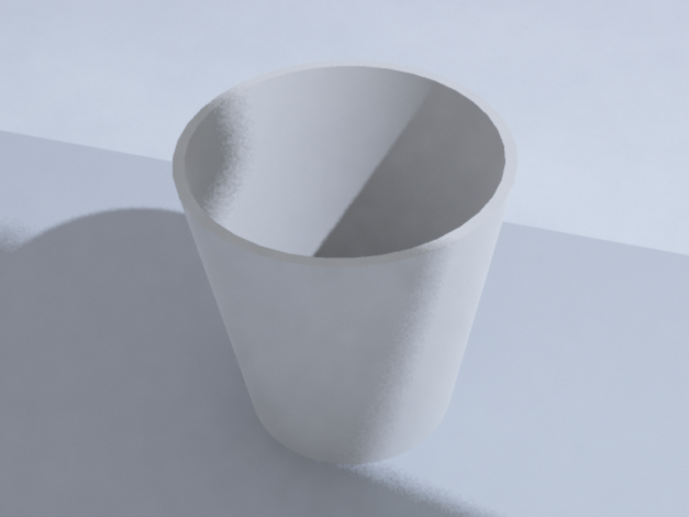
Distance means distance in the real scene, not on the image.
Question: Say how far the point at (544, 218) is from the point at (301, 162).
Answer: Approximately 112 millimeters.

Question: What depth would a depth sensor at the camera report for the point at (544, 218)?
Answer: Approximately 397 millimeters.

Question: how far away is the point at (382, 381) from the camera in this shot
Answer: Approximately 286 millimeters.

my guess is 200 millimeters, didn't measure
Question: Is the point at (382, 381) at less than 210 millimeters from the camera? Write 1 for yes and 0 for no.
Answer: 0

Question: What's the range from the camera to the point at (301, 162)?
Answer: Approximately 325 millimeters.

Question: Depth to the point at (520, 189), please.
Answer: Approximately 410 millimeters.

